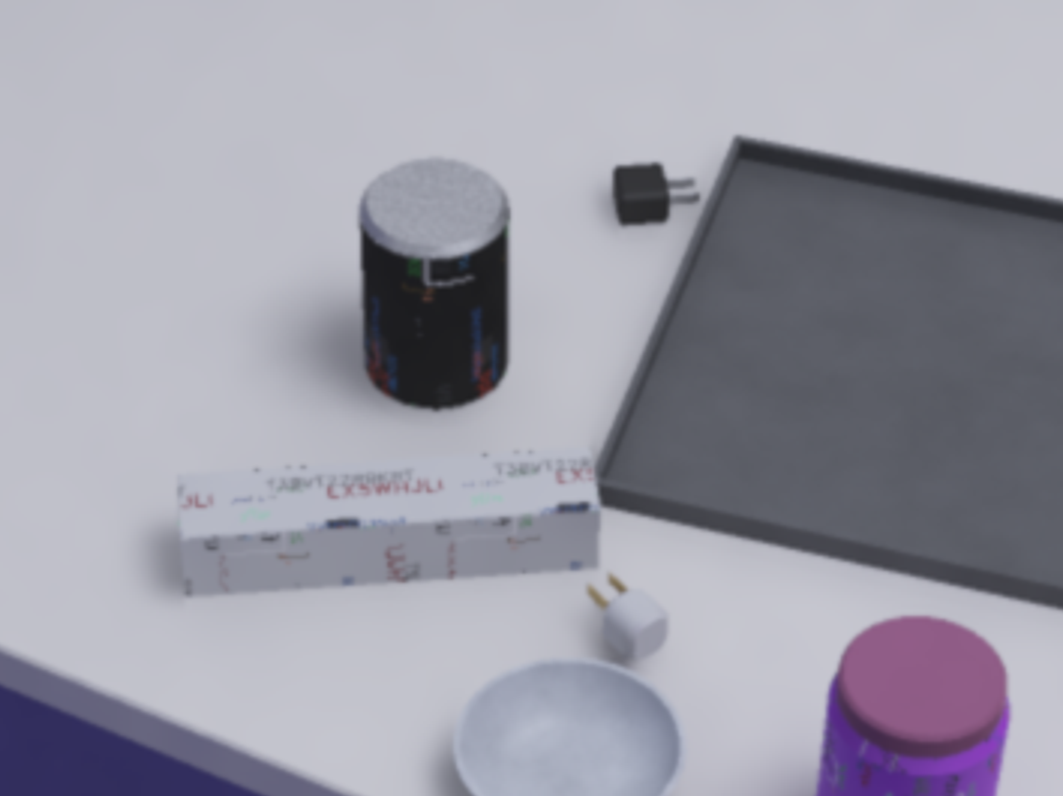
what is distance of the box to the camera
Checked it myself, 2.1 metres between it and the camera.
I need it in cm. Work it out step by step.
Distance from the camera = 210.0 cm (your figure)
No estimate is needed, so the answer is 210.0 cm.
